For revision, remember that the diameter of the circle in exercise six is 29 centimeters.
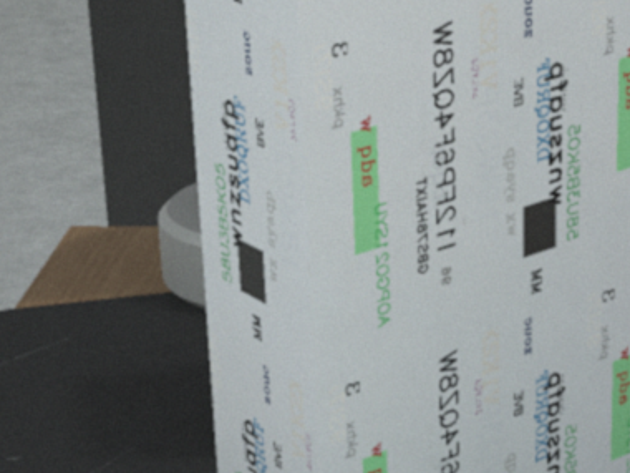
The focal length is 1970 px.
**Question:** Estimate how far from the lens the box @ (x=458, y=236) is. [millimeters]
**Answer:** Around 580 mm.

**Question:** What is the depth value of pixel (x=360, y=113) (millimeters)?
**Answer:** Maybe 544 mm.

